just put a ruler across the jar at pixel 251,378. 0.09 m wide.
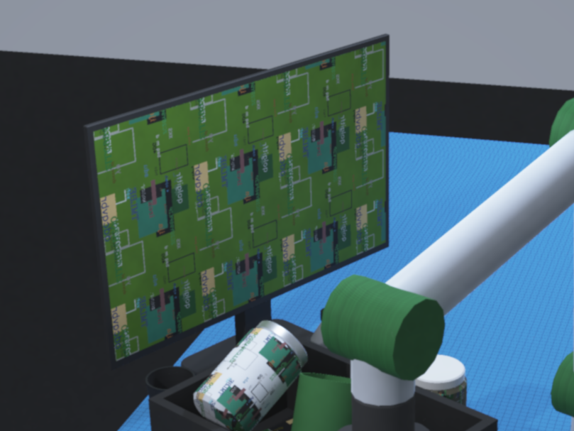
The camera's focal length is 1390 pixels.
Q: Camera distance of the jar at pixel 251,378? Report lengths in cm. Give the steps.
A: True size = 9.0 cm, as given
Endpoints: (226, 357), (277, 401)
Apparent size = √((277 − 226)² + (401 − 357)²) = 67 px
Depth = focal length × true size ÷ apparent size = 1390 × 9.0 ÷ 67 = 186.7 cm
